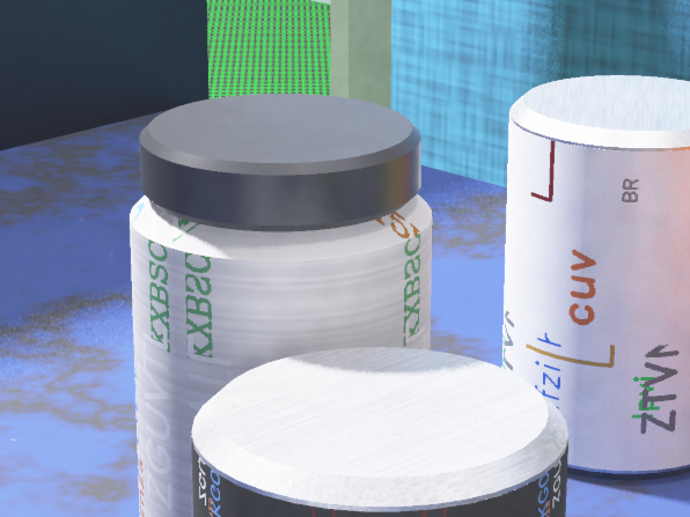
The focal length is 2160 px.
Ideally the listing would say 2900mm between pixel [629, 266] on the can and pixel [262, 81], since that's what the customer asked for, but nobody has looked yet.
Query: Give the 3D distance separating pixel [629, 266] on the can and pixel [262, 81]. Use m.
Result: 3.593
